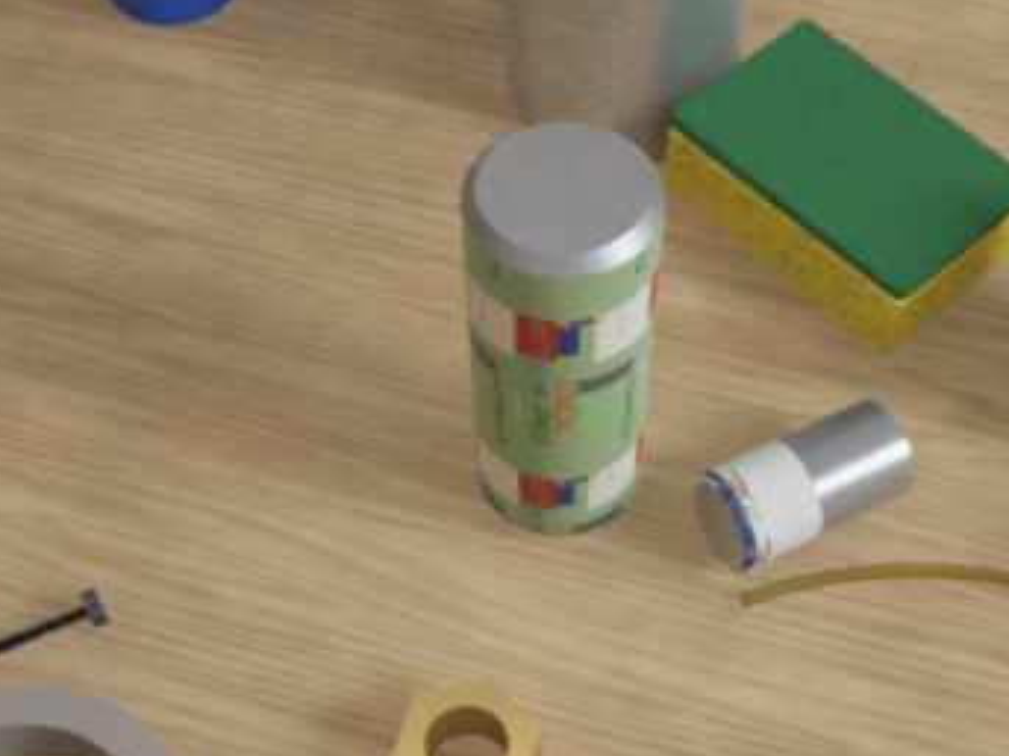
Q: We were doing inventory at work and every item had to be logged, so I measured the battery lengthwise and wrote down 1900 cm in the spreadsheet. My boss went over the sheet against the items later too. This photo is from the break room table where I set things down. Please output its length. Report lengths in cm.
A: Roughly 6.7 cm. The 1900 cm figure must have the wrong number or unit.
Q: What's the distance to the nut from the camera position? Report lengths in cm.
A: 48.6 cm
